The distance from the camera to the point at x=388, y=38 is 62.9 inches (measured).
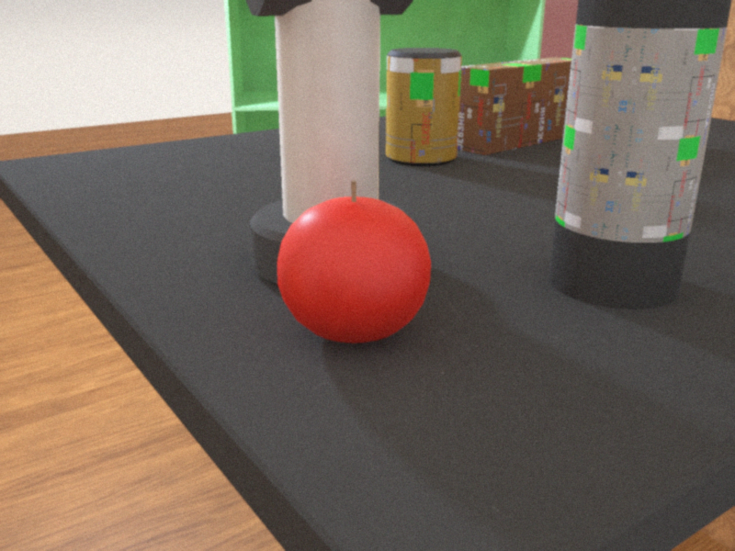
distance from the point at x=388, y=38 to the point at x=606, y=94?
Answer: 55.1 inches
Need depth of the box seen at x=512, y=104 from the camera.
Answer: 22.8 inches
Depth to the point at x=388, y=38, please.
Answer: 62.9 inches
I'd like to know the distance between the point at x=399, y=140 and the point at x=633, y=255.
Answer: 10.8 inches
